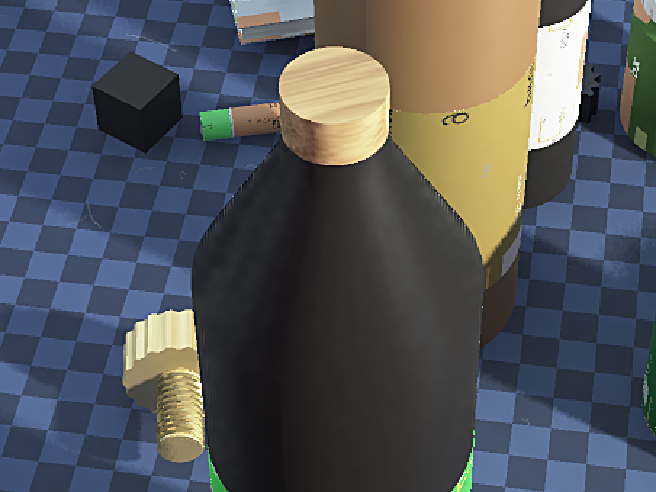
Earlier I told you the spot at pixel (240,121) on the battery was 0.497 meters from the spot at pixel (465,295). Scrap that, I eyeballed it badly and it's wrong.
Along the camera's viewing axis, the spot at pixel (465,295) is 0.567 meters out.
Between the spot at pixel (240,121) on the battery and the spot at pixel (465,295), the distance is 0.385 meters.
